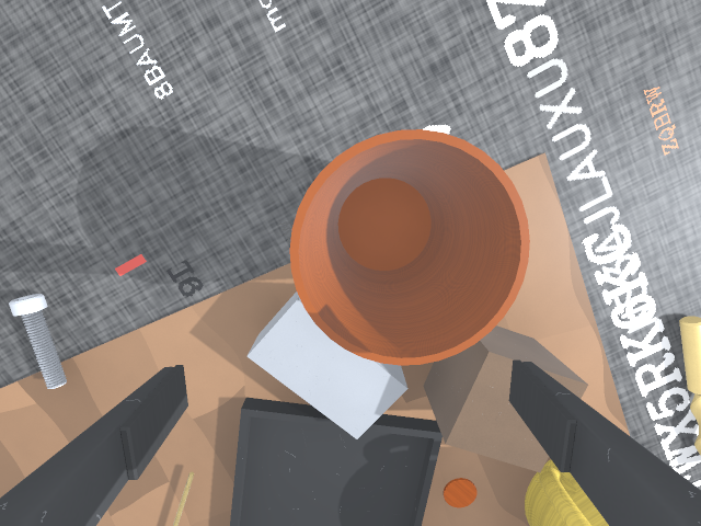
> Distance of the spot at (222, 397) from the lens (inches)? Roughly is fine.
9 inches
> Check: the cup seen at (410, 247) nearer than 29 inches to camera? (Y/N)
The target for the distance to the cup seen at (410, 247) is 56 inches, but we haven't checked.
Y
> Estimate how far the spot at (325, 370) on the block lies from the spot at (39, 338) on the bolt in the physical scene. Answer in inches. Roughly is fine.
7 inches
